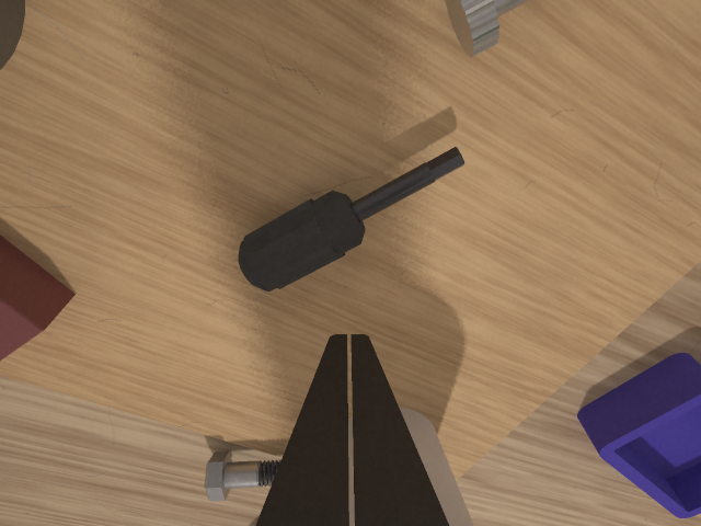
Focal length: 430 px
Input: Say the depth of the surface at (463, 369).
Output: 191 millimeters
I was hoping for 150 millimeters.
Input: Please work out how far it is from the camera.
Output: 191 millimeters
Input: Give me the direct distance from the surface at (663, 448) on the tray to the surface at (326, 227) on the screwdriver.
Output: 225 millimeters
